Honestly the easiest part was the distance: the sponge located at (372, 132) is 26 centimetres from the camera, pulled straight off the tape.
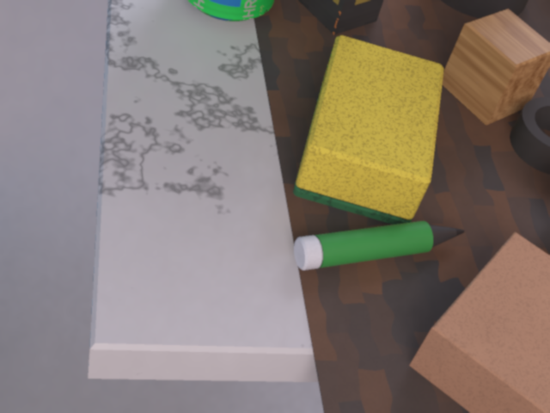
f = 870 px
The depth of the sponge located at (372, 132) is 26 centimetres.
